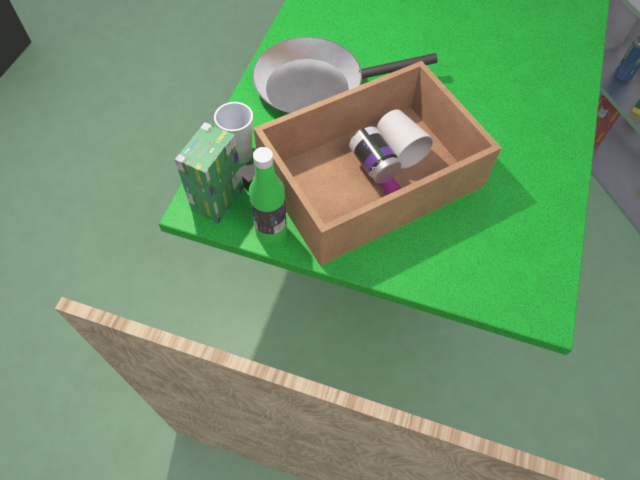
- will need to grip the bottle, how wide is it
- I'd estimate 0.057 meters.
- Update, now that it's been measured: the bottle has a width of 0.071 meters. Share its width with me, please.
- According to the information above, 0.071 meters.
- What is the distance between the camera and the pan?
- It's 1.603 meters away.
